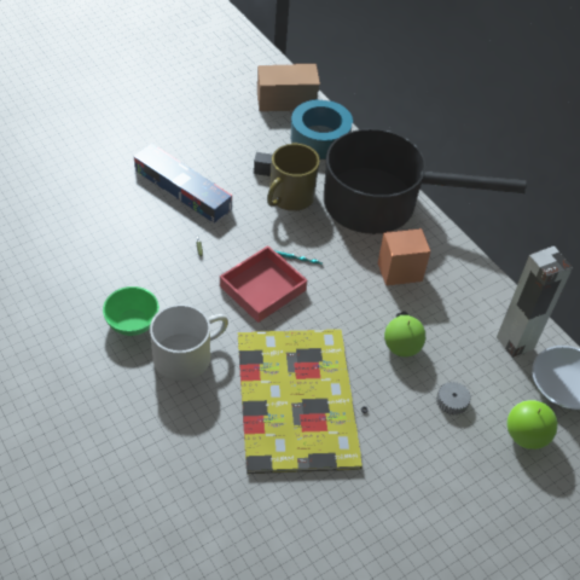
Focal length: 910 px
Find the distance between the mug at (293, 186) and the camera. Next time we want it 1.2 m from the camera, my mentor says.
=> 1.57 m
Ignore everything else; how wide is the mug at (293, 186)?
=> 0.08 m
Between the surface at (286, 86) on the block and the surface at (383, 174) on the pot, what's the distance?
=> 0.26 m
